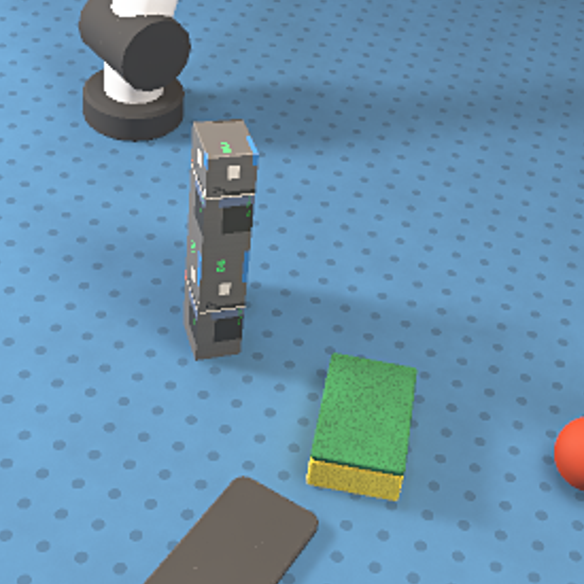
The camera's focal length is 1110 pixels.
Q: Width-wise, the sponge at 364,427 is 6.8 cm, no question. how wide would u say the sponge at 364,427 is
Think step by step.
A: Physical size ≈ 6.8 cm (from the question)
No estimate is needed, so the answer is 6.8 cm.
